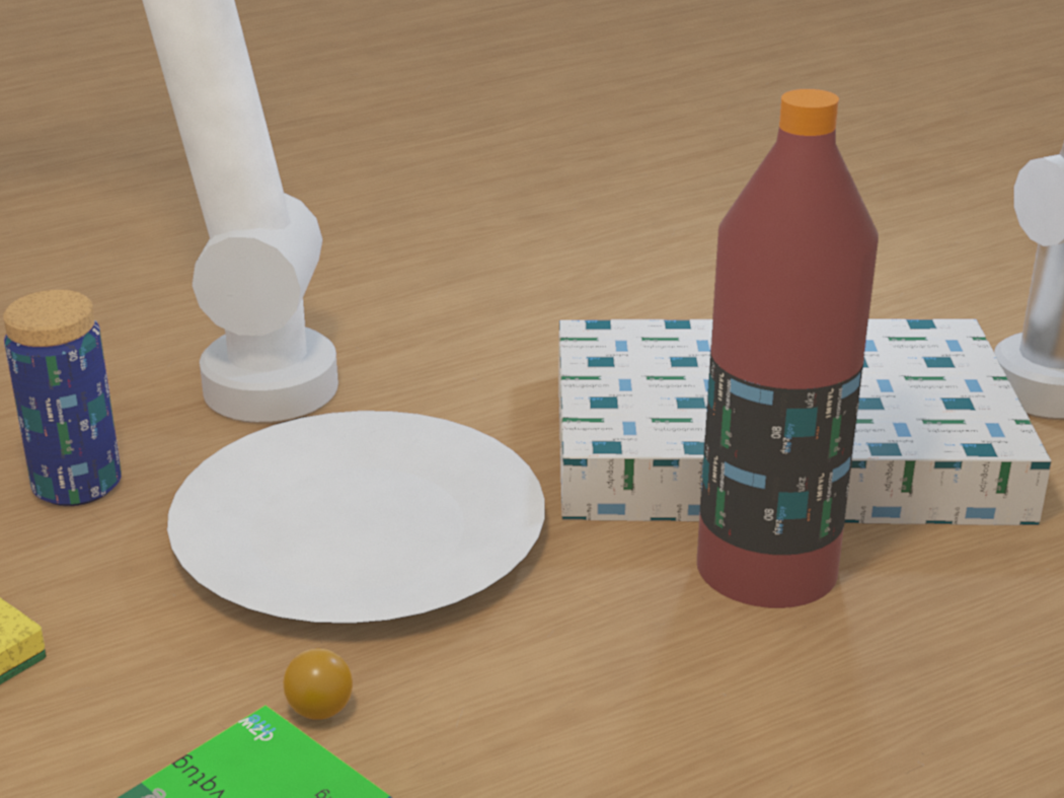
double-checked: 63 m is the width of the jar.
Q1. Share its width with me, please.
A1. It looks closer to 63 mm, so I'd double-check that 63 m.

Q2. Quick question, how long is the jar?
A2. Approx. 150 mm.

